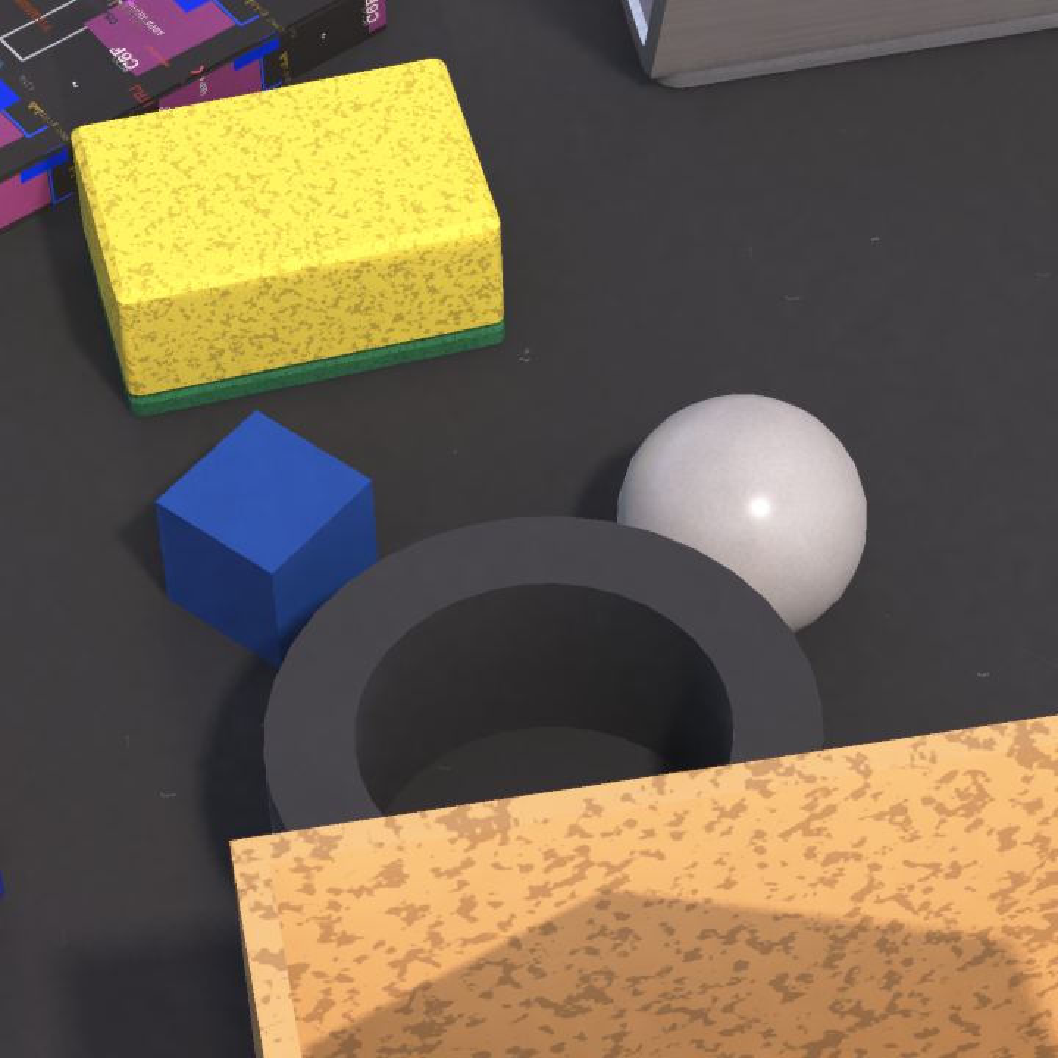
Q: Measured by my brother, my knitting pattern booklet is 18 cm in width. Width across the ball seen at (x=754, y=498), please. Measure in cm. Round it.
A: 5
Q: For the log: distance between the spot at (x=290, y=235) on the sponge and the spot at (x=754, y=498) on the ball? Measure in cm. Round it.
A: 13
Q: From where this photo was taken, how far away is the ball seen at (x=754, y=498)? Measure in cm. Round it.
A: 101
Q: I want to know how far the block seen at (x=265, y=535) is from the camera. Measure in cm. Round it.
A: 102
